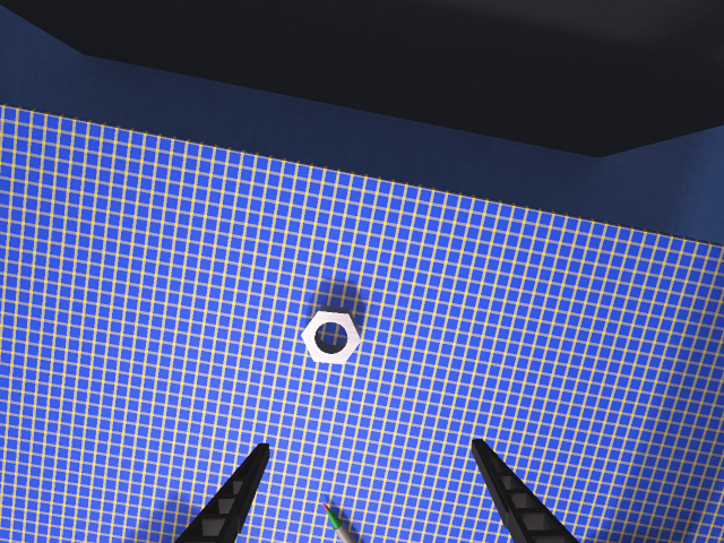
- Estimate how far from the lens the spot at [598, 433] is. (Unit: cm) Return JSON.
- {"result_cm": 26.5}
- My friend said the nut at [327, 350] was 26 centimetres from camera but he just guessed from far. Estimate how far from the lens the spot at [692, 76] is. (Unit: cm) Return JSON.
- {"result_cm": 45.4}
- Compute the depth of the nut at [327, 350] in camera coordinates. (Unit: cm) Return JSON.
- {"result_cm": 24.6}
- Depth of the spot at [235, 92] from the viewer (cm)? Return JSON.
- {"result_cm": 85}
